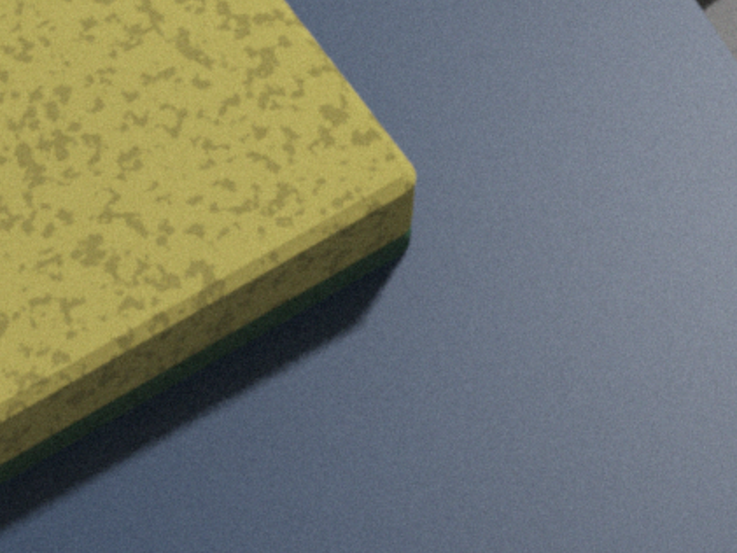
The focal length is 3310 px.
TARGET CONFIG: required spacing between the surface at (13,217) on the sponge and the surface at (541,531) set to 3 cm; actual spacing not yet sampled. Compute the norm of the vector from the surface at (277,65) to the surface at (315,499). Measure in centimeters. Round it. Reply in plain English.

The surface at (277,65) and the surface at (315,499) are 7 cm apart.

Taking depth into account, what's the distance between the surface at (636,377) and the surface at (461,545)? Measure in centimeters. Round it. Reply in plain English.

As the crow flies, the surface at (636,377) to the surface at (461,545) is 4 cm.

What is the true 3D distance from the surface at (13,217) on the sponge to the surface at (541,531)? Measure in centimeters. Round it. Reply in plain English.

Taking depth into account, the surface at (13,217) on the sponge and the surface at (541,531) are 10 cm apart.

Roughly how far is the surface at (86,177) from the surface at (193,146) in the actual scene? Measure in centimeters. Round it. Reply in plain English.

In the real scene, the surface at (86,177) and the surface at (193,146) are separated by 2 cm, point to point.

